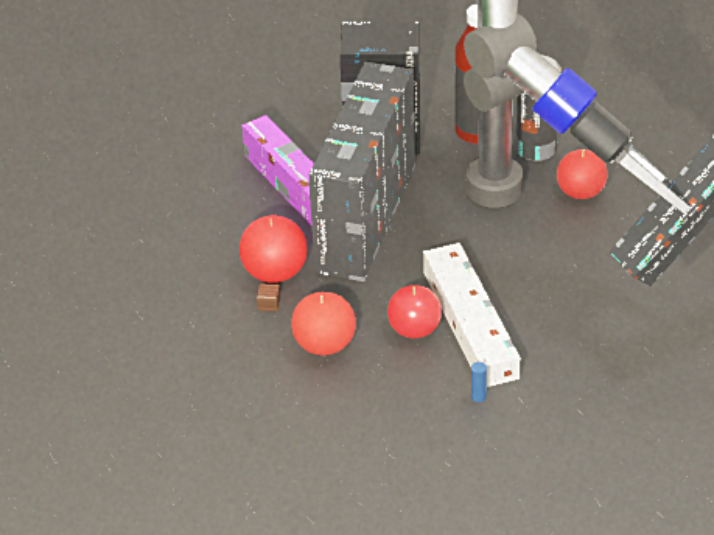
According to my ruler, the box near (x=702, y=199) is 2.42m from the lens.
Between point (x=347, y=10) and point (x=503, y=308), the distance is 0.76m.
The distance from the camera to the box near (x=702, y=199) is 2.42m.
